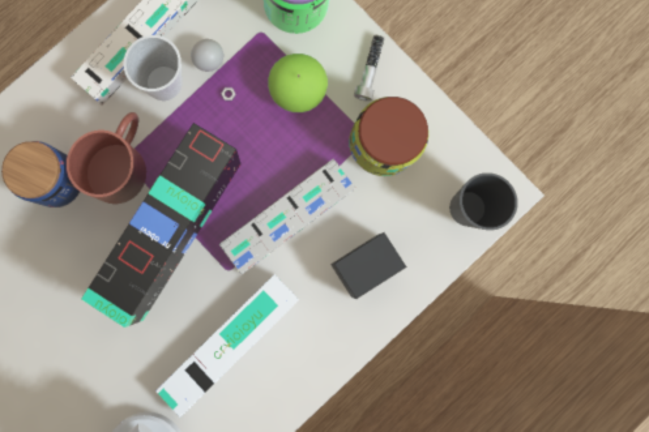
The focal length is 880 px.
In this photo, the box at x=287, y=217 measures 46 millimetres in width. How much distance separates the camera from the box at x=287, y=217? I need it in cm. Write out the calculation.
Physical span: about 4.6 cm (given)
Edge pixels: (276, 201), (298, 231)
Span in pixels = sqrt((298 - 276)^2 + (231 - 201)^2) = 37 px
Depth = focal length * physical span / span in pixels = 880 * 4.6 / 37 = 109.4 cm
